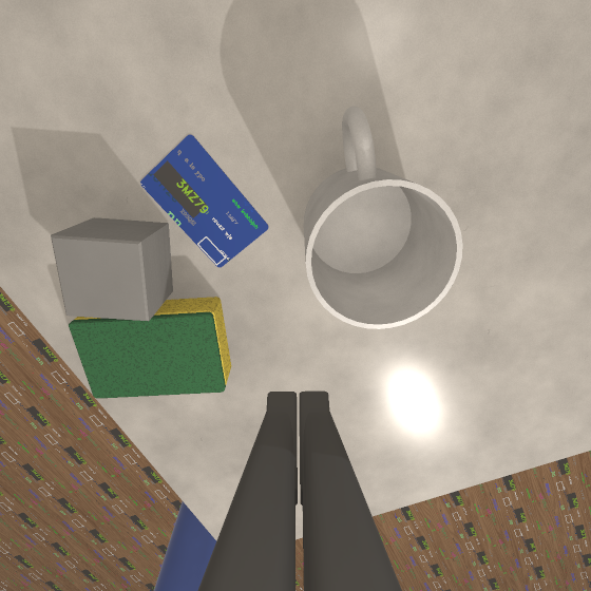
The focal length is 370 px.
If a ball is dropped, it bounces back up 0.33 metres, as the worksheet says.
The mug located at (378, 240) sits 0.284 metres from the camera.
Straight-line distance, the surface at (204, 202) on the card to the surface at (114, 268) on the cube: 0.081 metres.
